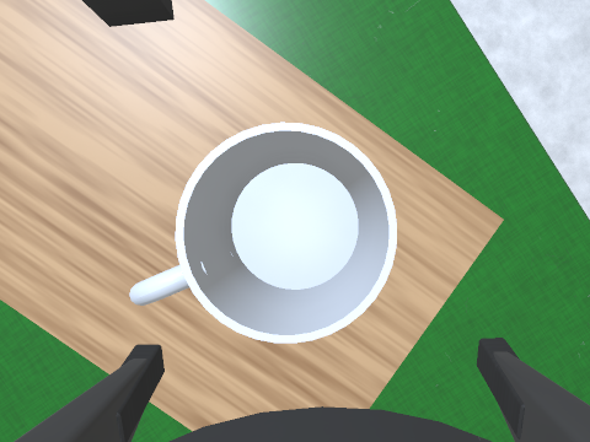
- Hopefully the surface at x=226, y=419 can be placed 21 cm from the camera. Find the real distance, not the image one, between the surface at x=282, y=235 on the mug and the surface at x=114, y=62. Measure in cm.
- Approx. 13.9 cm.
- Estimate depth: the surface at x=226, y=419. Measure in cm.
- Approx. 27.4 cm.
